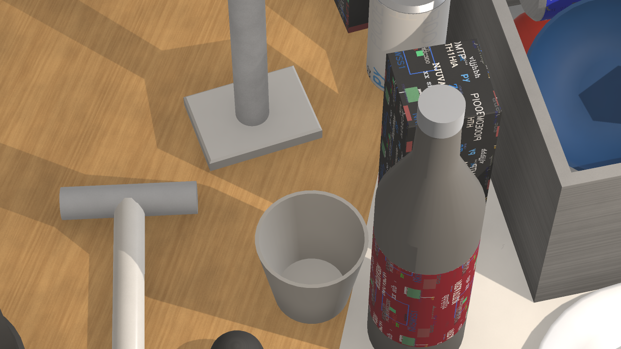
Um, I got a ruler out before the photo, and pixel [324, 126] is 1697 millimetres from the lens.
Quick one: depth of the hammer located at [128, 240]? 1585 millimetres
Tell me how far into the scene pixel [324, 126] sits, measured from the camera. 1697 millimetres
